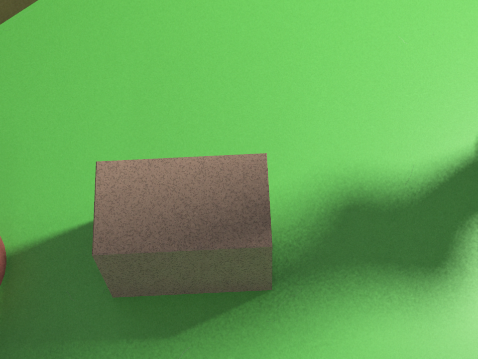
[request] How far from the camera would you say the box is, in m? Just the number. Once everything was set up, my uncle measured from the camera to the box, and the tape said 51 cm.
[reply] 0.51
